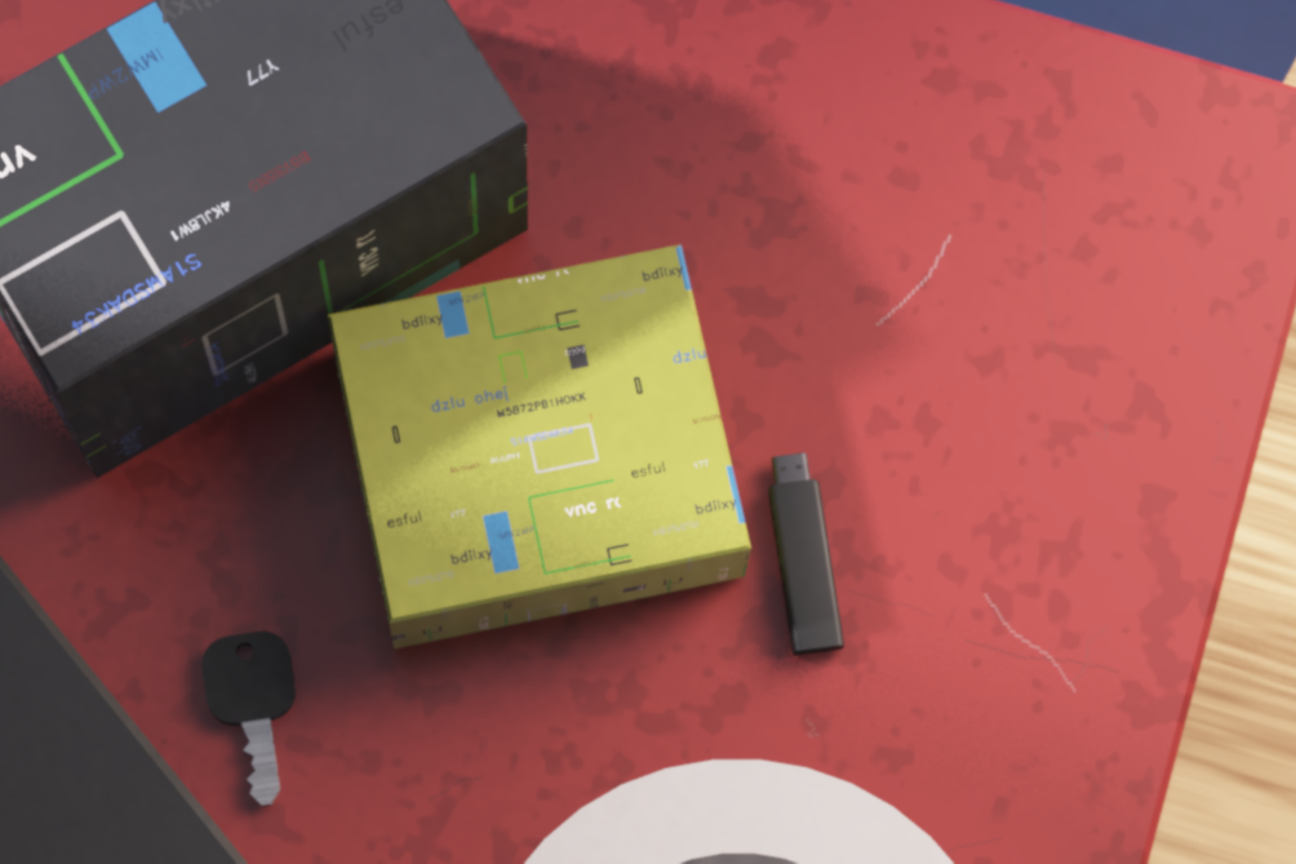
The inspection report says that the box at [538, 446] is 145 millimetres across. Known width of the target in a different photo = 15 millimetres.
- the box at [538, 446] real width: 145 millimetres
